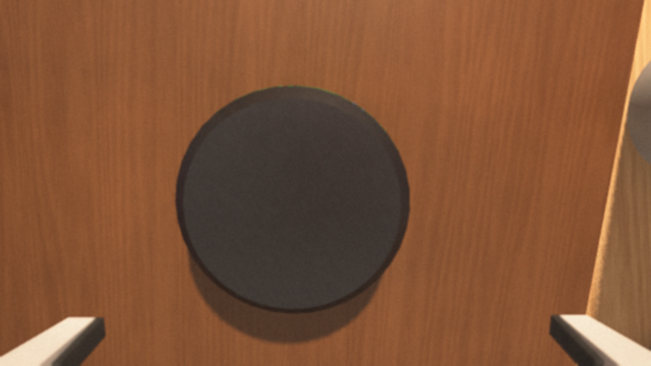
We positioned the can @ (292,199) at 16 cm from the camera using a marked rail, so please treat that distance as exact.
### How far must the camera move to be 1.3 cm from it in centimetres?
14.7 cm

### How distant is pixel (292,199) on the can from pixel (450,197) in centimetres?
~7.3 cm

